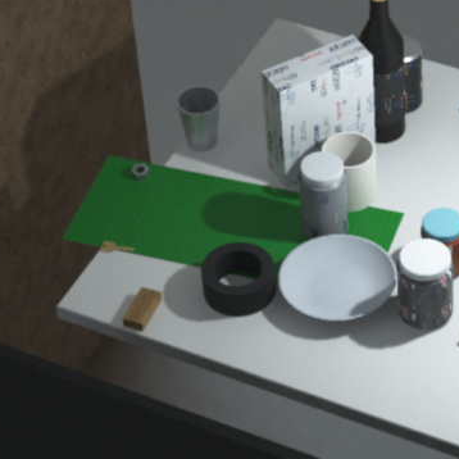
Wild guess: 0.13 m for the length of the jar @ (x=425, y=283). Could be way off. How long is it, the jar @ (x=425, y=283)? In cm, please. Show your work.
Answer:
Depth ≈ 336.9 cm
Edges: (425, 239), (425, 328)
Size in pixels = 328 − 239 = 89 px
Focal length ≈ 2240 px
True size = depth × size in pixels / focal length = 336.9 × 89 / 2240 = 13.4 cm
